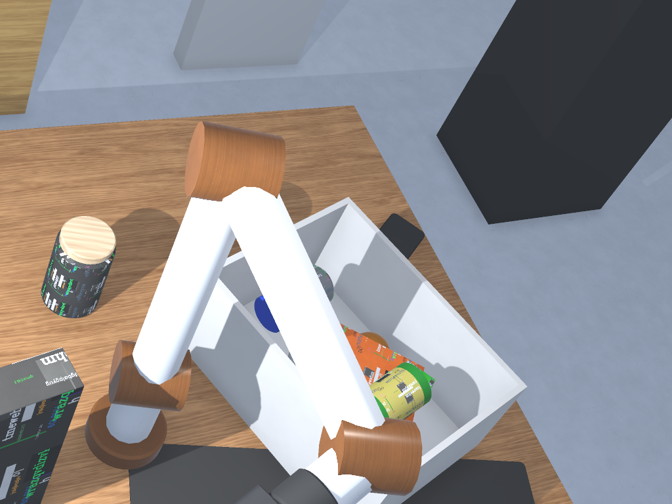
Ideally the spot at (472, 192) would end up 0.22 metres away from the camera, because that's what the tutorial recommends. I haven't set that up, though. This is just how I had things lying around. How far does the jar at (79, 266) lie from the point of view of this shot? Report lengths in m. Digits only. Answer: 1.73
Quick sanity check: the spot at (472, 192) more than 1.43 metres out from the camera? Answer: yes
